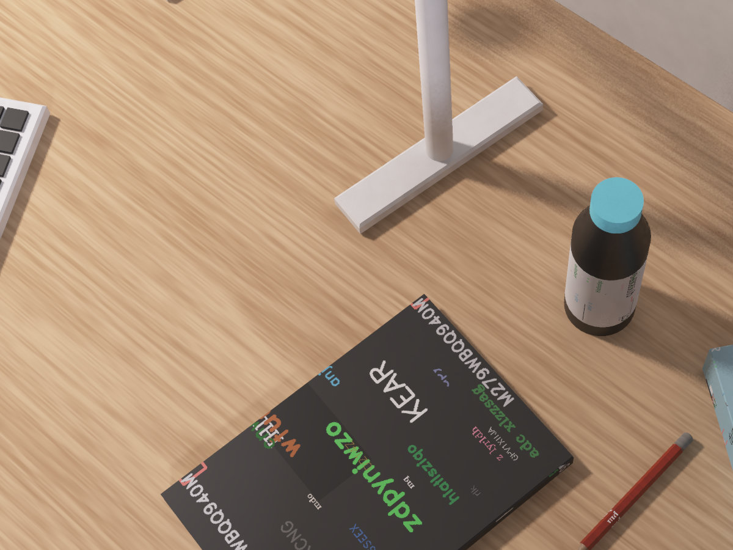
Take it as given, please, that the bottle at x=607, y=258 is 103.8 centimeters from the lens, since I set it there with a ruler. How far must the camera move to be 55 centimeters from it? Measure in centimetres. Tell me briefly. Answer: That comes to 48.8 centimeters.
